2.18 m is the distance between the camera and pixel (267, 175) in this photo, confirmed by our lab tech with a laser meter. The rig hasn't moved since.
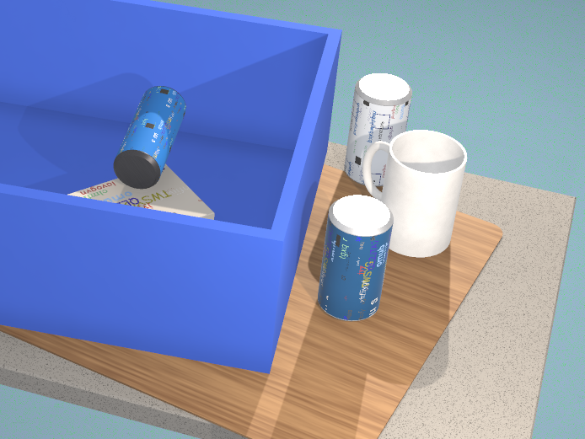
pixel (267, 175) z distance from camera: 2.18 m.
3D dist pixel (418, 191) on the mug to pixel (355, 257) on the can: 0.19 m.
